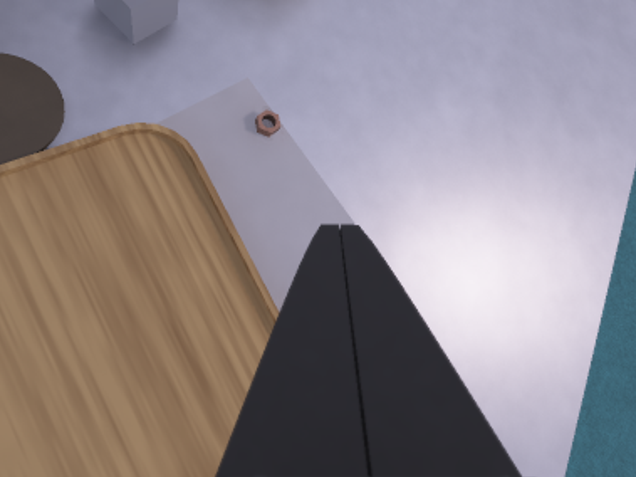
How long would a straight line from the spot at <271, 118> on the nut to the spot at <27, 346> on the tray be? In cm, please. 23.4 centimetres
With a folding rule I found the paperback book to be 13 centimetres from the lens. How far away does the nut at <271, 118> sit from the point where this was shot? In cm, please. 35.2 centimetres
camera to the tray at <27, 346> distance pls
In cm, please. 27.7 centimetres
